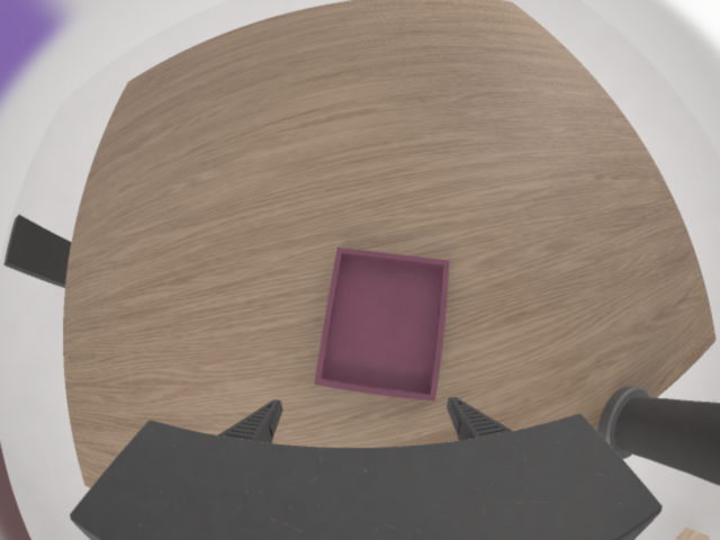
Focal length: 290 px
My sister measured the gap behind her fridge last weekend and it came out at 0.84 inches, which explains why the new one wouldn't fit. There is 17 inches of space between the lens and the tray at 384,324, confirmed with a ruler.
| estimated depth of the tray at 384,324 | 17 inches |
